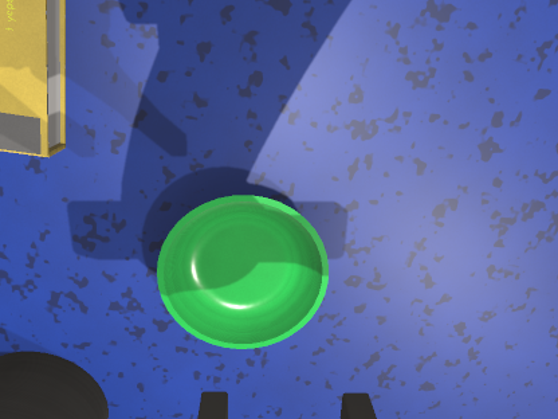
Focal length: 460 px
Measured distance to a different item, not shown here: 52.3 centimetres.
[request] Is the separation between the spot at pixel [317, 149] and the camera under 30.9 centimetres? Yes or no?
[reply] yes
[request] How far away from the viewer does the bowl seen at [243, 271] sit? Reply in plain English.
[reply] The range from the camera to the bowl seen at [243, 271] is 22.9 centimetres.
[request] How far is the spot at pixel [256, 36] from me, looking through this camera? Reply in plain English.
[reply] Measured from the camera, the spot at pixel [256, 36] is 19.9 centimetres away.
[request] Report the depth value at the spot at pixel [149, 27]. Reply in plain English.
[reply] The camera is separated from the spot at pixel [149, 27] by 19.4 centimetres.
